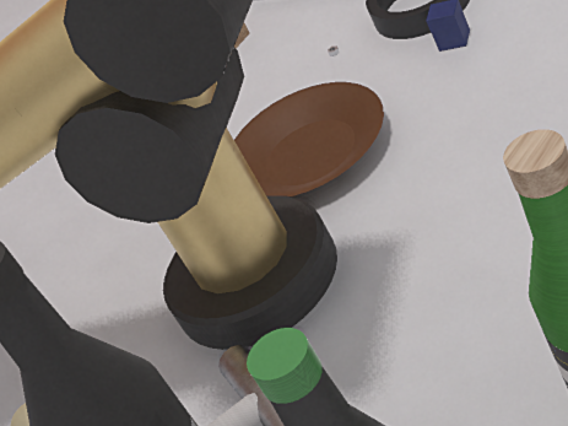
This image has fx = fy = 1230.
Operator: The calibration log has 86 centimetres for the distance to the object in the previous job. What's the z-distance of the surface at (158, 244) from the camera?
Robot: Measured from the camera, the surface at (158, 244) is 106.3 centimetres away.
